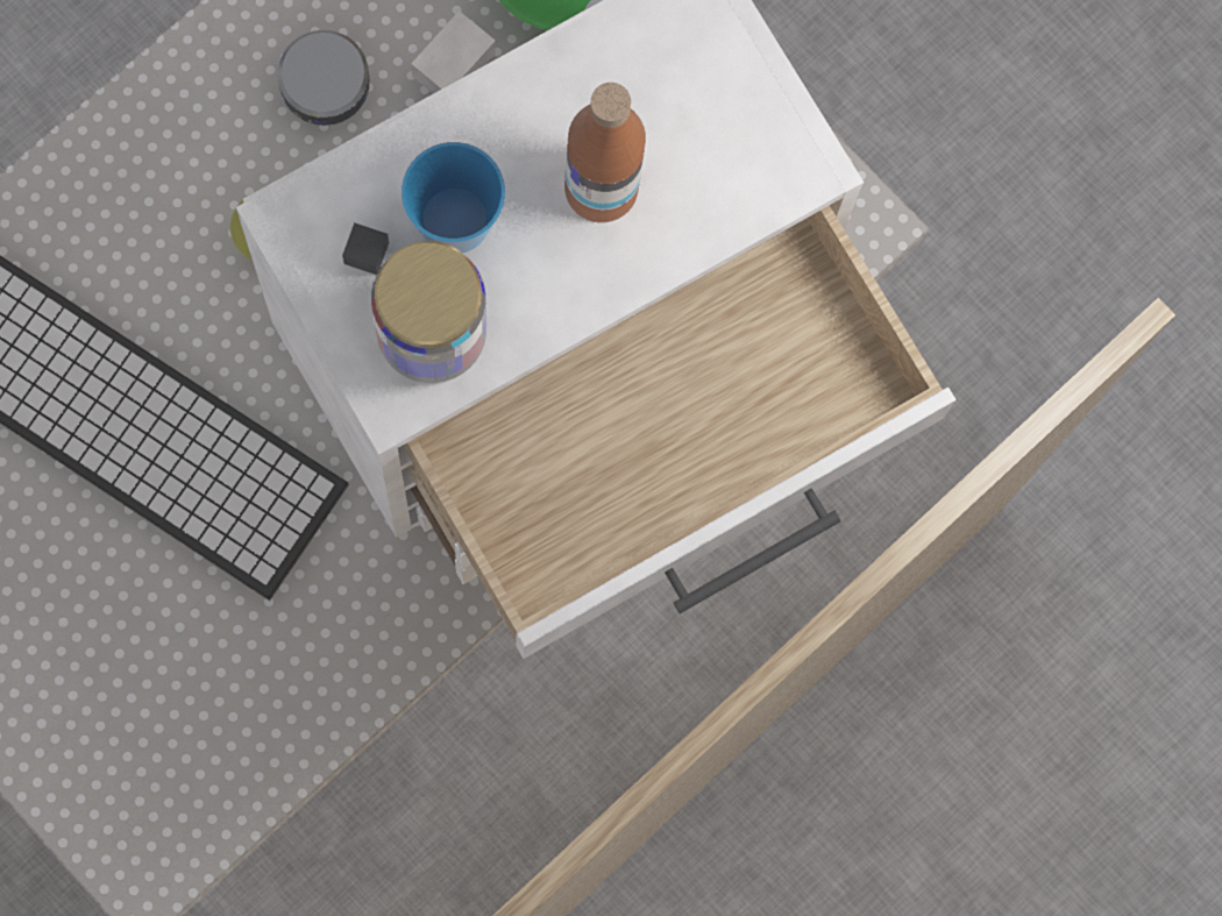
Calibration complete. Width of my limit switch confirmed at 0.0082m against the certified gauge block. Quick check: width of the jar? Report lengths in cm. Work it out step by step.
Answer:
Depth ≈ 241.0 cm
Endpoints: (373, 311), (485, 311)
Span in pixels = 485 - 373 = 112 px
Focal length ≈ 3180 px
Actual span = depth * span in pixels / focal length = 241.0 * 112 / 3180 = 8.5 cm
